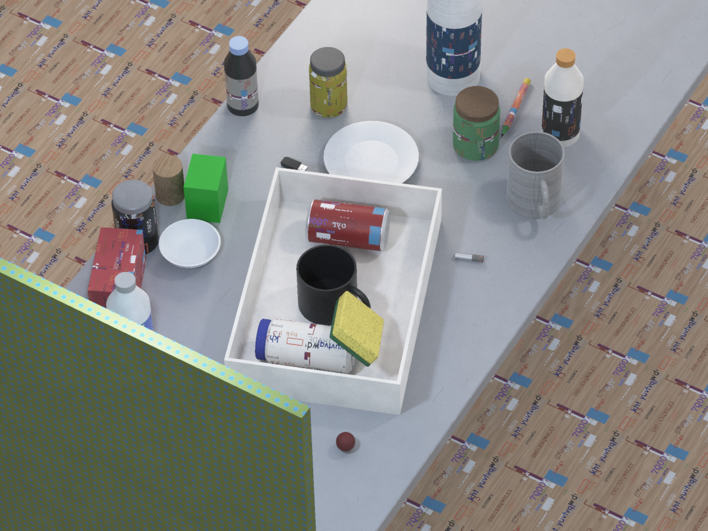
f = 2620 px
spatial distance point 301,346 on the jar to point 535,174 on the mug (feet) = 1.5
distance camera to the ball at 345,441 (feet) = 12.4
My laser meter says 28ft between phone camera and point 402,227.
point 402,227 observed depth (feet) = 28
